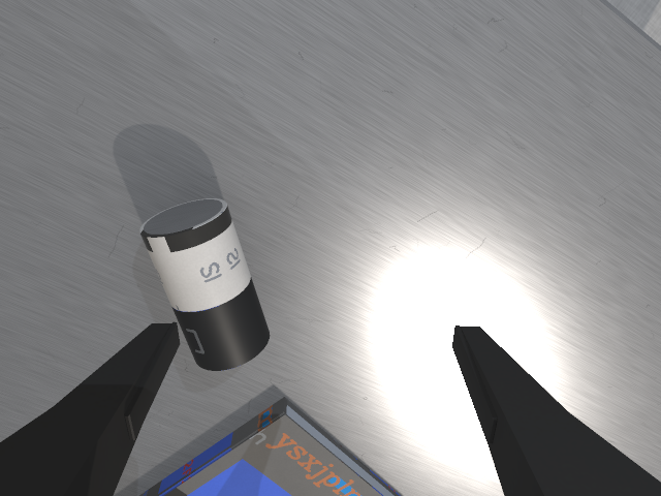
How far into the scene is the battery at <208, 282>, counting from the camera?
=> 175 mm.
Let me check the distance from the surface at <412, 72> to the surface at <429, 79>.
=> 7 mm.
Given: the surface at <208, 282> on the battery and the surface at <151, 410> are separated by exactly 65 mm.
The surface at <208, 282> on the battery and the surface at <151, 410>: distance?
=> 65 mm.
